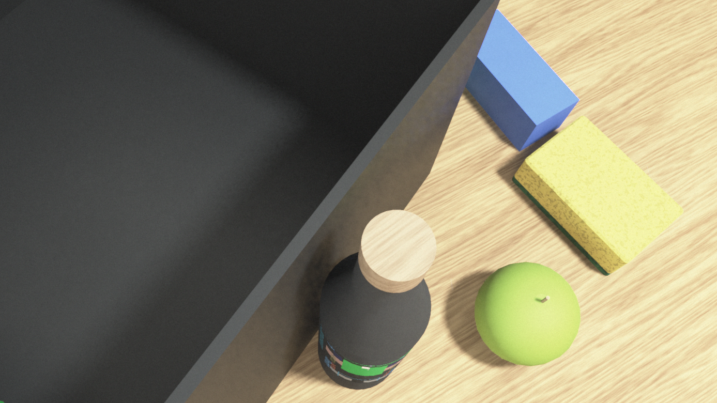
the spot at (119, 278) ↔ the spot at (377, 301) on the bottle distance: 26.8cm.
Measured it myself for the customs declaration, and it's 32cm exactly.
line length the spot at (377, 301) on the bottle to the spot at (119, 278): 32cm.
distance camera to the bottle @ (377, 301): 31.6cm.
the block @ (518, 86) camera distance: 59.7cm.
